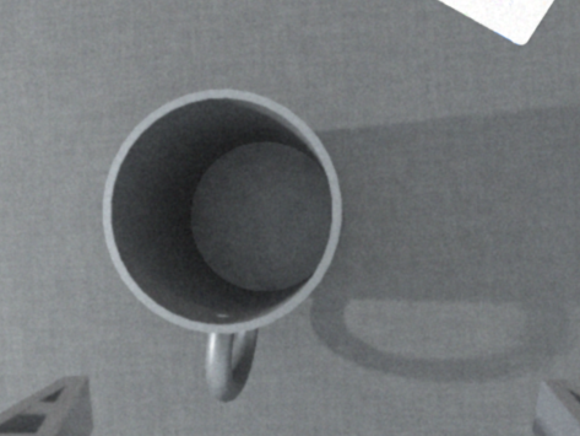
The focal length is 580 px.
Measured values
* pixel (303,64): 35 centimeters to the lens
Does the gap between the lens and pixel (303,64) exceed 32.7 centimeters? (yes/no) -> yes
